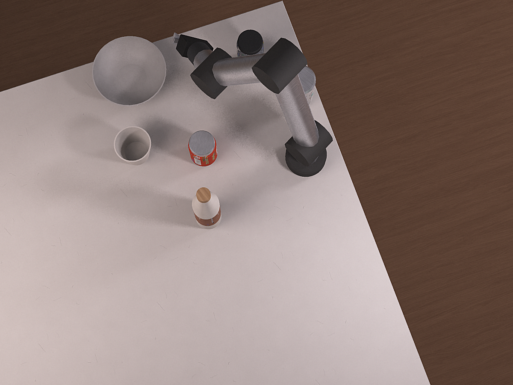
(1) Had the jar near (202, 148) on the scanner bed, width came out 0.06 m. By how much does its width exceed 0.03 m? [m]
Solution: 0.03 m
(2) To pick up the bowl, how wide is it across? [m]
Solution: about 0.17 m
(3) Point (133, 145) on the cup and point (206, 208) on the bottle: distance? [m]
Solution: about 0.3 m
